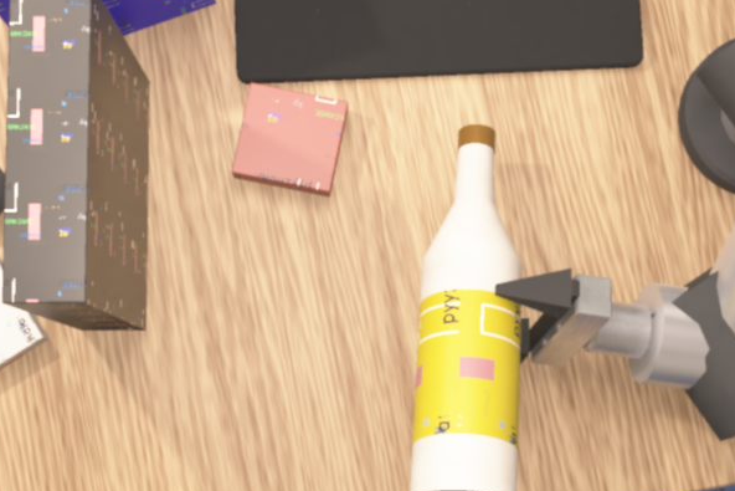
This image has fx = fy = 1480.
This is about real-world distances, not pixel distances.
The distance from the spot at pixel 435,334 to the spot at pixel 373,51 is 272 mm.
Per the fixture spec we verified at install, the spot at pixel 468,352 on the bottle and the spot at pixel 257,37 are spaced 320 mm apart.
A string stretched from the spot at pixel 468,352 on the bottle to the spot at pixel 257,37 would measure 320 mm.
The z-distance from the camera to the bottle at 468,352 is 1006 mm.
